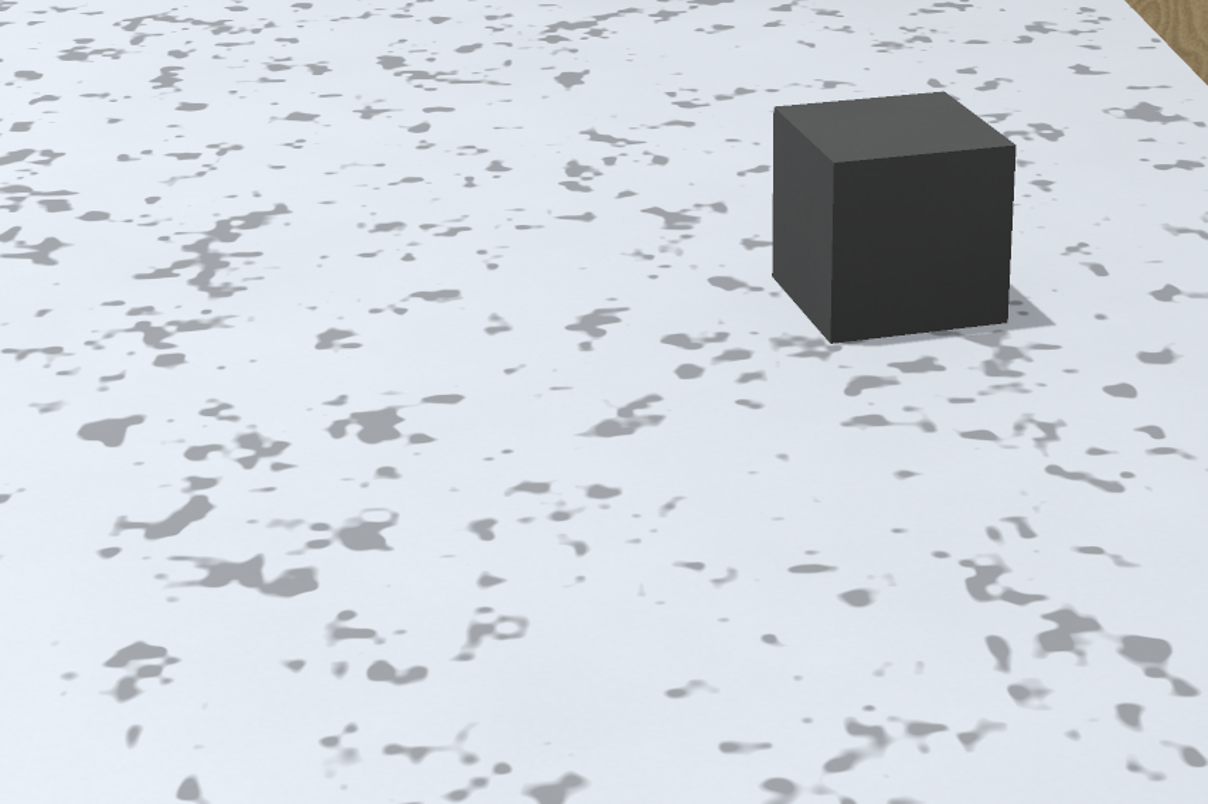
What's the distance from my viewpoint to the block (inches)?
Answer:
13 inches.
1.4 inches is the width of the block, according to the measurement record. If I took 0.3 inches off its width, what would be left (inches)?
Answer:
1.1 inches.
